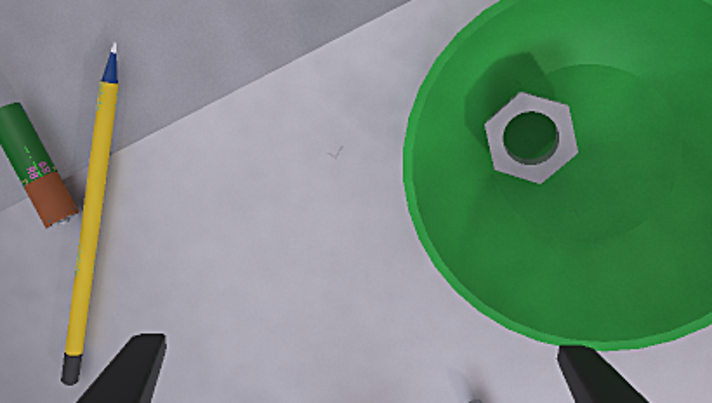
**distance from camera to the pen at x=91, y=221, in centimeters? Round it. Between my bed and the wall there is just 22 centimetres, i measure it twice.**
28 centimetres

